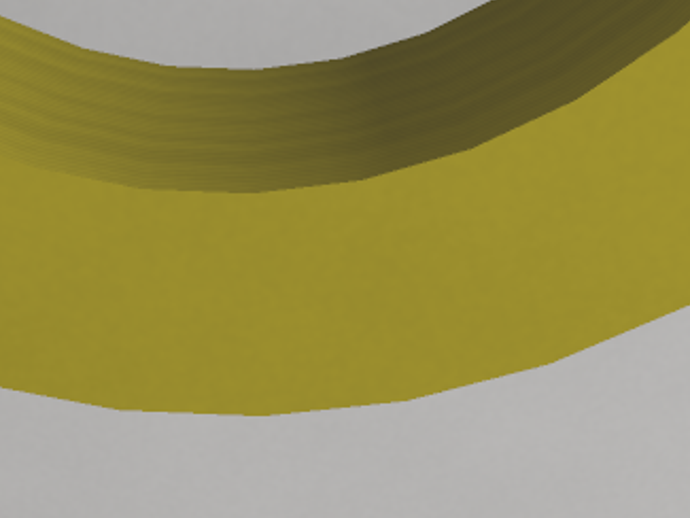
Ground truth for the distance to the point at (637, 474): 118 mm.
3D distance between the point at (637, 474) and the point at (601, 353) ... 13 mm.
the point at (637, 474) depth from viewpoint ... 118 mm.
